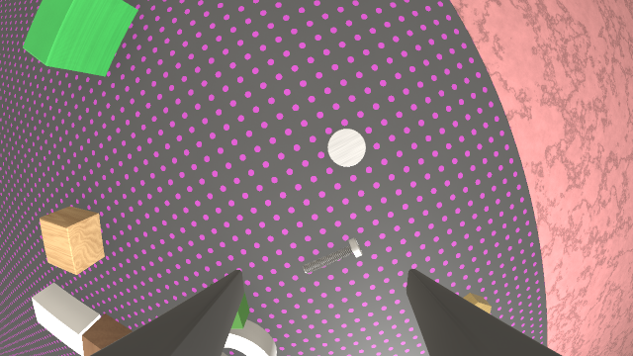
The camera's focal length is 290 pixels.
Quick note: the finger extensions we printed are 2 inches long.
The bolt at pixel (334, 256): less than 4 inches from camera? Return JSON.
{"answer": false}
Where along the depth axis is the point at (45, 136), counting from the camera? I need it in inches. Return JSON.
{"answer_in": 6}
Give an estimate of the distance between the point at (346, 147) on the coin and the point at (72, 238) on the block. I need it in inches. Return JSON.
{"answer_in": 7}
